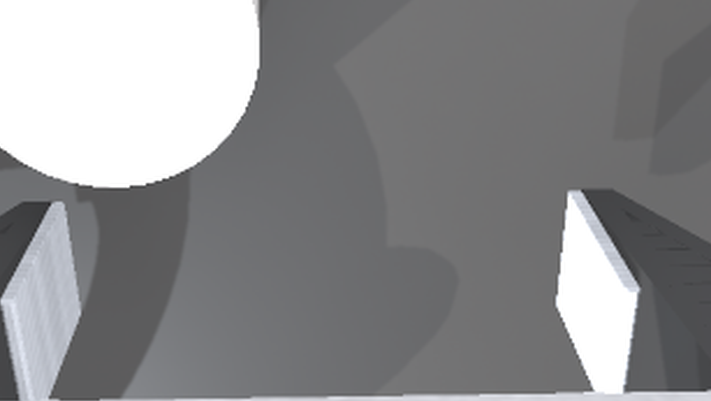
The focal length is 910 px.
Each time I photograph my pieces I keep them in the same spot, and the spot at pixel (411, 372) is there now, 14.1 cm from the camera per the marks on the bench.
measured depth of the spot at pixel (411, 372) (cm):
14.1
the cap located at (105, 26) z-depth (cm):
9.3
